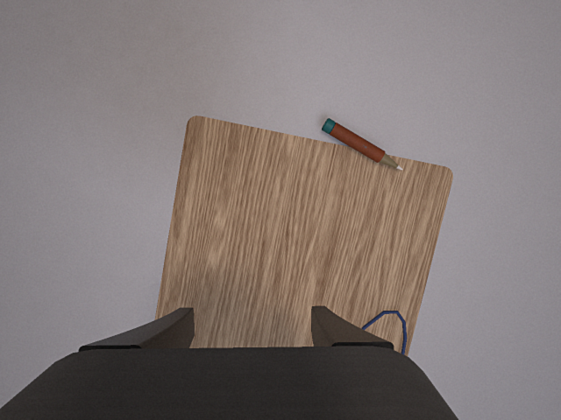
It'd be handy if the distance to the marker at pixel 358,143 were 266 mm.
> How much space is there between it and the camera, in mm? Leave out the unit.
294
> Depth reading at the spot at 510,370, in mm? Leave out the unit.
340
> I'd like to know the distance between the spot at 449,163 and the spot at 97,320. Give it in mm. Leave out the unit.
381
